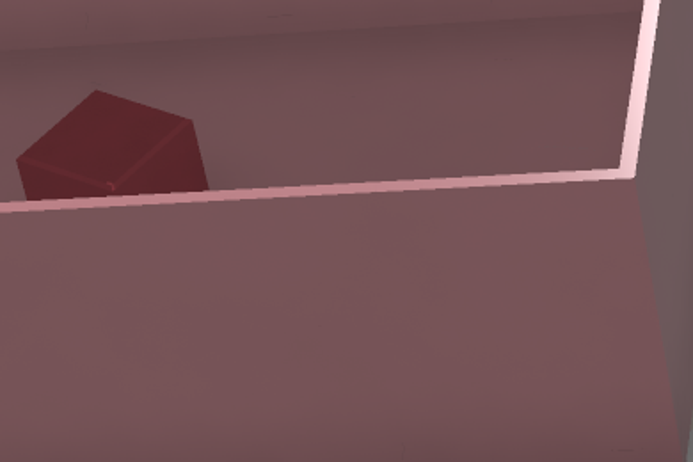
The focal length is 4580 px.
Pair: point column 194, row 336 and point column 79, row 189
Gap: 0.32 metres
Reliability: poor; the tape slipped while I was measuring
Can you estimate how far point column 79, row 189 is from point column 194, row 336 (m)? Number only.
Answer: 0.13
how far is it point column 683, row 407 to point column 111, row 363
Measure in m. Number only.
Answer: 0.18
